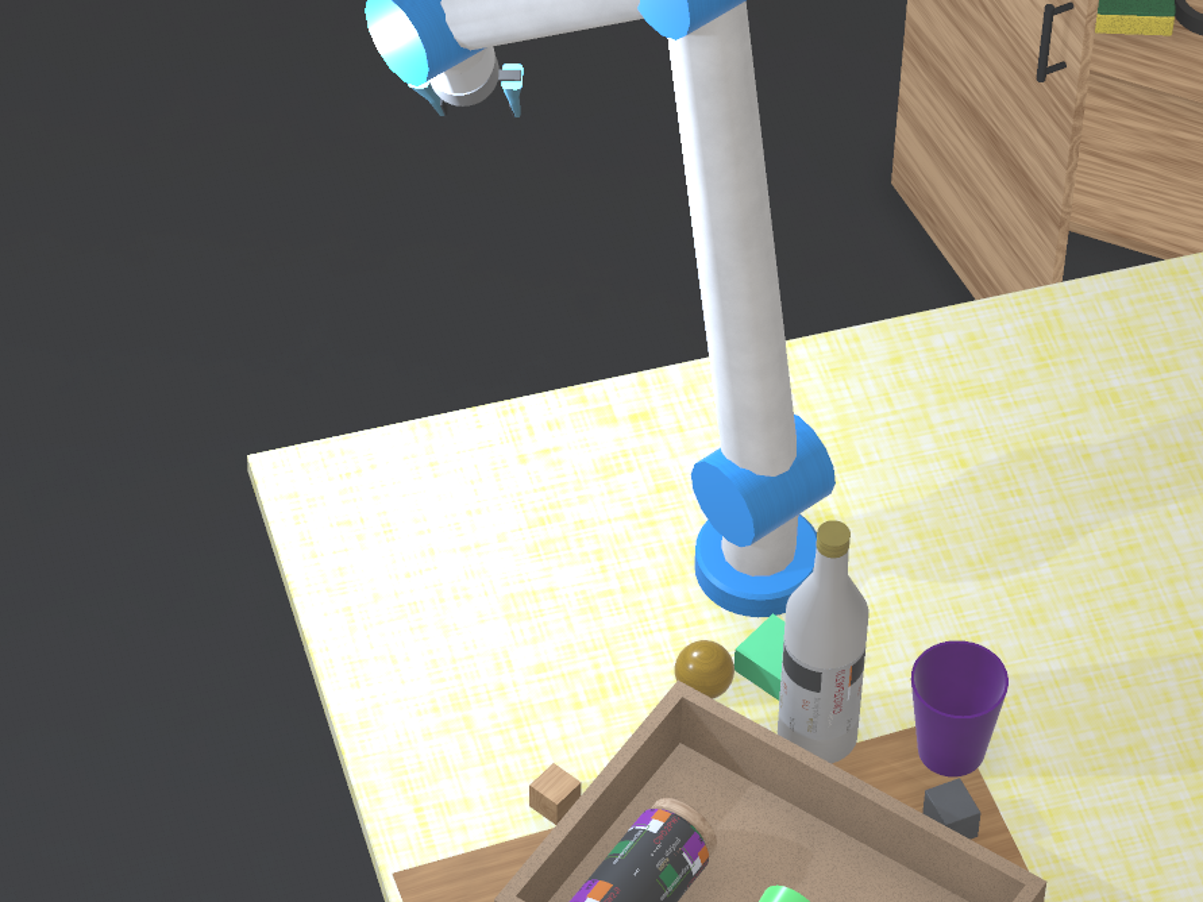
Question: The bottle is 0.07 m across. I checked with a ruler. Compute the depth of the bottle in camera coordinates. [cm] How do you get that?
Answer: True size ~ 7.0 cm (from the question)
Opposite edges: (785, 637), (865, 644)
Size in pixels = sqrt((865 - 785)**2 + (644 - 637)**2) = 80 px
Focal length ~ 4950 px
Distance from the camera = focal length * true size / size in pixels = 4950 * 7.0 / 80 = 433.1 cm
